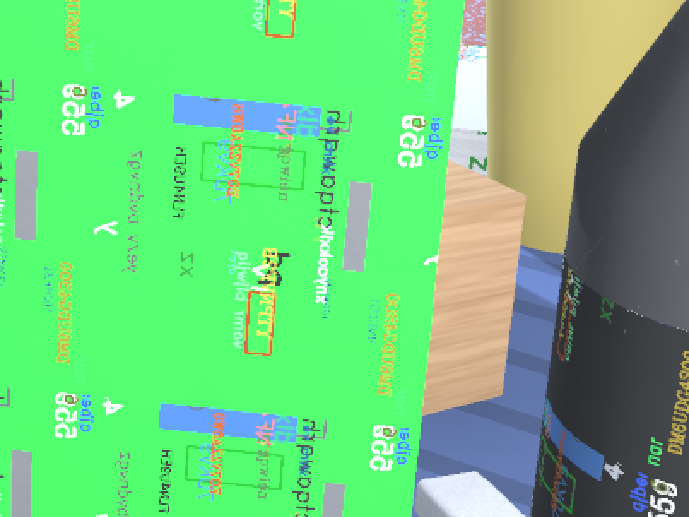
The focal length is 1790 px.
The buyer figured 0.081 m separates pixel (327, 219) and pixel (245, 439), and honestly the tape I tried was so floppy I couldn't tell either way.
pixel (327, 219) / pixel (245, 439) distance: 0.04 m
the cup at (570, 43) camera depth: 0.605 m
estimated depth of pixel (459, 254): 0.496 m
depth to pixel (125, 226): 0.277 m
